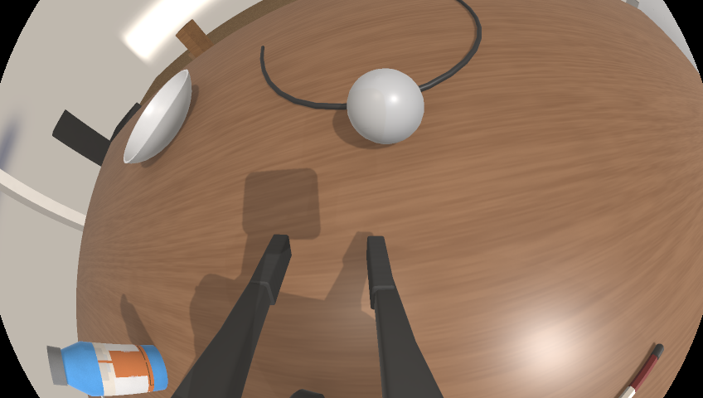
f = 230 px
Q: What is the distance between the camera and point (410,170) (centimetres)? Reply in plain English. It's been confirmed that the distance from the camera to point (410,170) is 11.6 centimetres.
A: The stated value is 11.6 centimetres.
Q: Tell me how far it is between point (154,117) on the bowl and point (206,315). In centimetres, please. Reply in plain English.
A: Straight line: 31.4 centimetres.
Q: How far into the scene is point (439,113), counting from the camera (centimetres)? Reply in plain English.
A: That's 12.3 centimetres.
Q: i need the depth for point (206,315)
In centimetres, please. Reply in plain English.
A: 12 centimetres.
